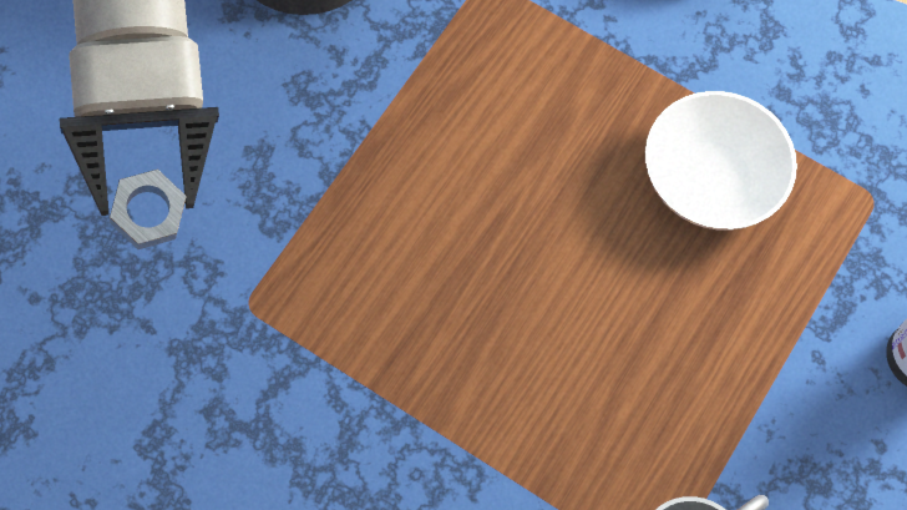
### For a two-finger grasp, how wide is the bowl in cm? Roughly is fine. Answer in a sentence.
For the bowl, the width is 11 cm.

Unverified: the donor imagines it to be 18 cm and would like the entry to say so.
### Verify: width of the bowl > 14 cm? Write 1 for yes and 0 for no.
0

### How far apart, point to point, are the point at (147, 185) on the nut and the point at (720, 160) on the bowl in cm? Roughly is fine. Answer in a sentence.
Taking depth into account, the point at (147, 185) on the nut and the point at (720, 160) on the bowl are 52 cm apart.

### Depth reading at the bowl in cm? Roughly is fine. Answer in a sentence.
The distance from the camera to the bowl is 121 cm.

